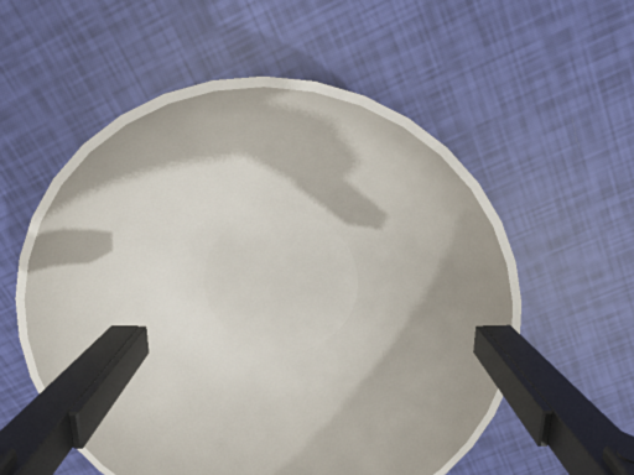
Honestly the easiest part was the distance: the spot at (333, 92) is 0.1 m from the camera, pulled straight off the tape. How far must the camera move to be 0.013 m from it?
That comes to 0.087 m.
